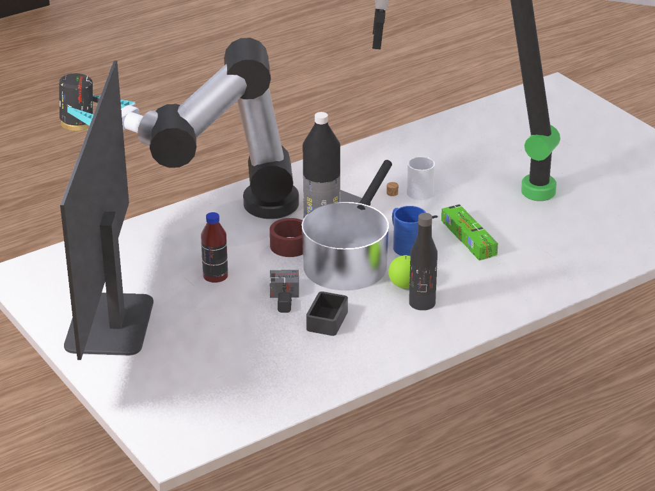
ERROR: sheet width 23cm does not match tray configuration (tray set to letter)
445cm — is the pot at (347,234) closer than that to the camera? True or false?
True
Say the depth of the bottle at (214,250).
About 368cm
